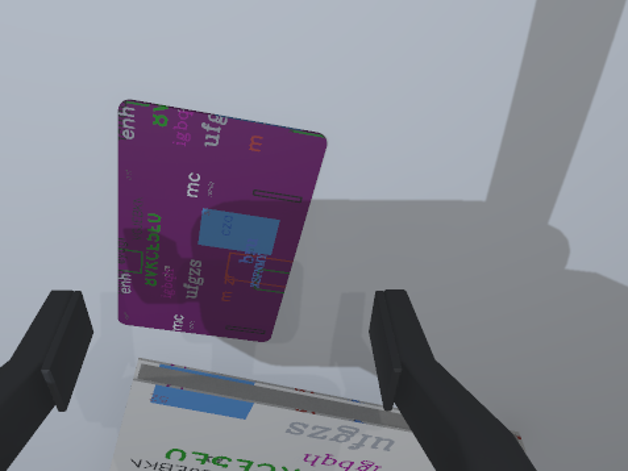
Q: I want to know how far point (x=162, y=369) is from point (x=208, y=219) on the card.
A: 75 millimeters
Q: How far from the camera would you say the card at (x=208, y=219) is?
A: 152 millimeters
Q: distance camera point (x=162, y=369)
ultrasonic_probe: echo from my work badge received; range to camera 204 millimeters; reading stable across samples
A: 196 millimeters
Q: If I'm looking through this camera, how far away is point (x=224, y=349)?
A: 192 millimeters
